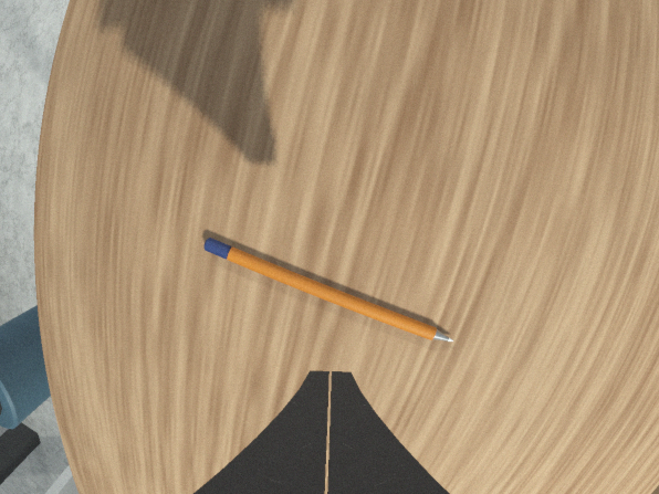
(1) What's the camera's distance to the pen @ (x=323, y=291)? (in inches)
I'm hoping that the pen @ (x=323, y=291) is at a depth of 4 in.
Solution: Looks like 6.9 in.
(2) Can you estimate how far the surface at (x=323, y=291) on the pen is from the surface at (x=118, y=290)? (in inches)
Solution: Roughly 4.9 in in a straight line.
